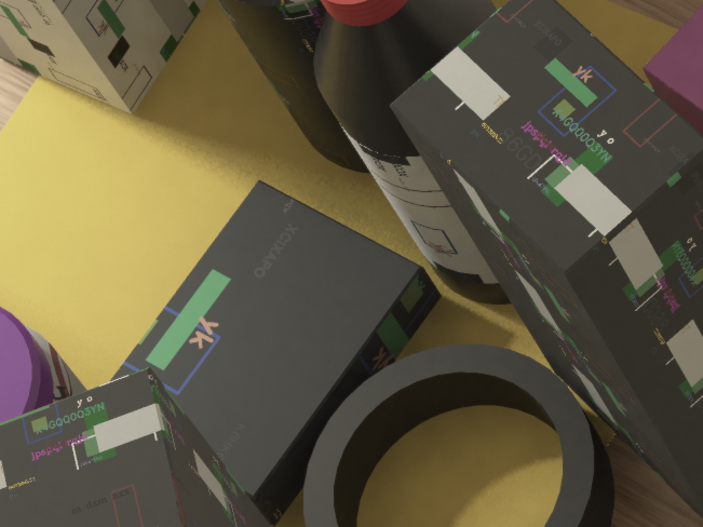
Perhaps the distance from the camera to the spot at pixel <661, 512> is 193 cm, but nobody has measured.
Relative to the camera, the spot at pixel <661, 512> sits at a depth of 161 cm.
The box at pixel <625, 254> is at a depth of 146 cm.
